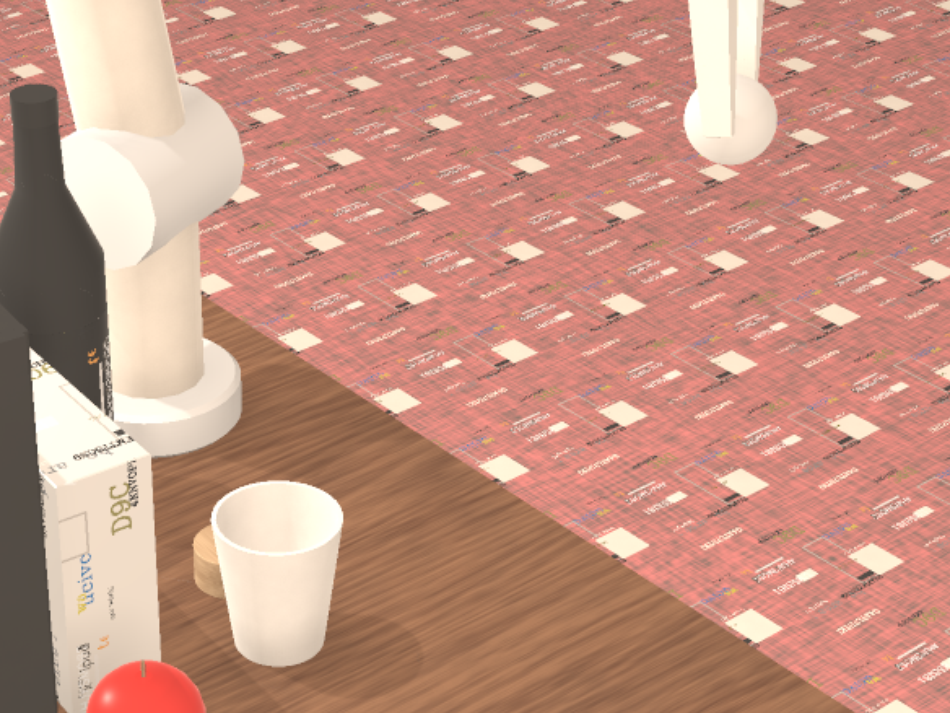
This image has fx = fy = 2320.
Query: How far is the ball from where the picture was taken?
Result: 1.29 meters
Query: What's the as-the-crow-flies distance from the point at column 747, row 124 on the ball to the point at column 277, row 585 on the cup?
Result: 0.38 meters
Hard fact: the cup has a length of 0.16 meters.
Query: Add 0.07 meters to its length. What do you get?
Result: 0.23 meters
